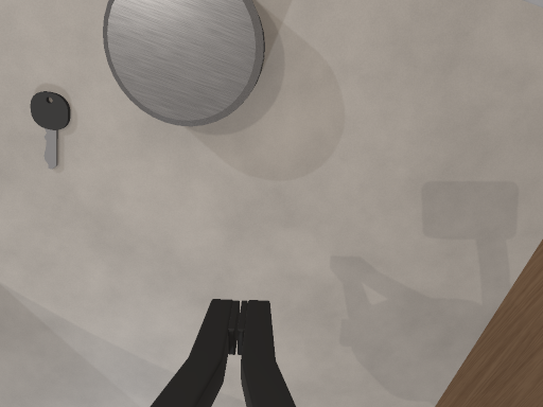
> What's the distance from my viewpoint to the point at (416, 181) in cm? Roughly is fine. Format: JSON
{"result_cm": 26}
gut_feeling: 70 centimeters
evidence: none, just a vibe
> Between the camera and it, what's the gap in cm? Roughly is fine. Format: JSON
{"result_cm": 26}
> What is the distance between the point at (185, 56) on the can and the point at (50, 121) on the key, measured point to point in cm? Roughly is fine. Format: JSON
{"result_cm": 11}
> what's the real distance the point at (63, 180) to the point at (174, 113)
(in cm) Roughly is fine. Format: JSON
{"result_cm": 11}
